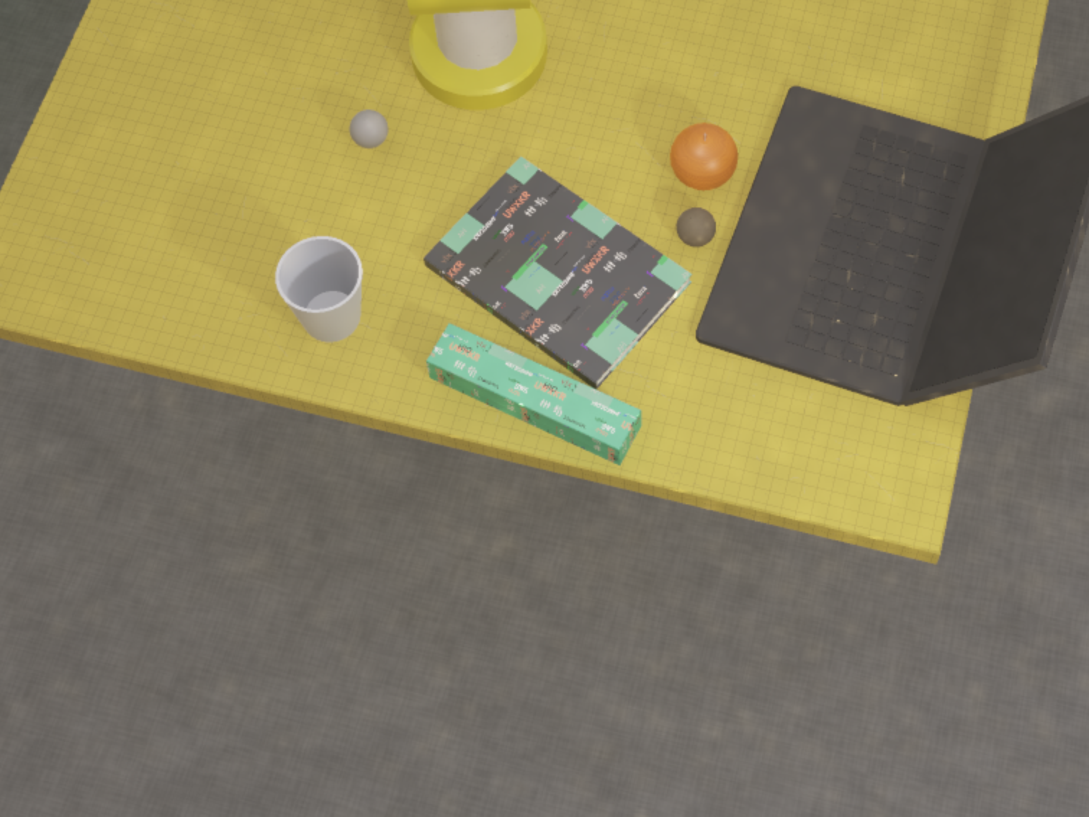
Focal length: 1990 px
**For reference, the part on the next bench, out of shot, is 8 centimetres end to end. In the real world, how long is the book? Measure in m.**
0.22 meters.

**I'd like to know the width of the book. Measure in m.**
0.15 meters.

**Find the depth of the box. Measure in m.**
1.88 meters.

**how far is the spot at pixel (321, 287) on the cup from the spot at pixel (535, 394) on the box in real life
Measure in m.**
0.25 meters.

